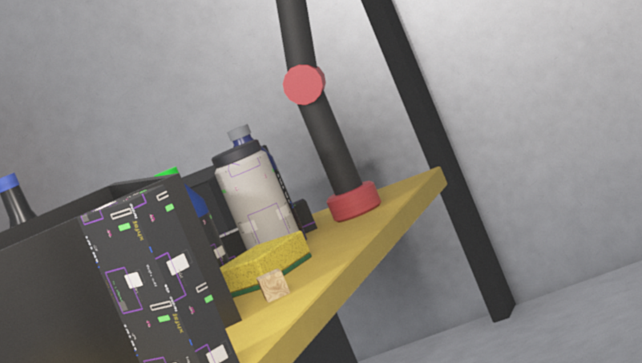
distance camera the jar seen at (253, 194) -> about 1.93 metres
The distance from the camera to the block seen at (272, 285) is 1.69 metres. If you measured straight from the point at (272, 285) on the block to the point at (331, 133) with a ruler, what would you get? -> about 0.43 metres
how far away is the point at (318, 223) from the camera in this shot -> about 2.18 metres
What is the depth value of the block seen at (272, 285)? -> 1.69 metres
